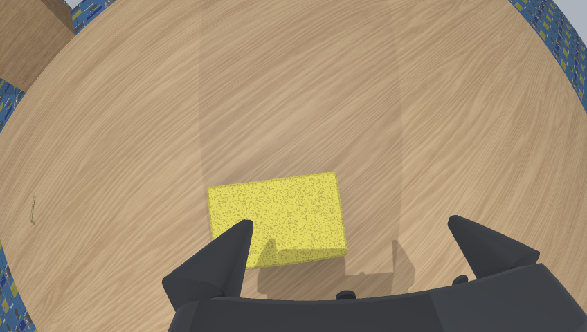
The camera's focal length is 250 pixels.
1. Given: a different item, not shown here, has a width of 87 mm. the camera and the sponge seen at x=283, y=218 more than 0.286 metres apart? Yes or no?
No
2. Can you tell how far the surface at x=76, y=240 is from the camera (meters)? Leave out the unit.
0.197
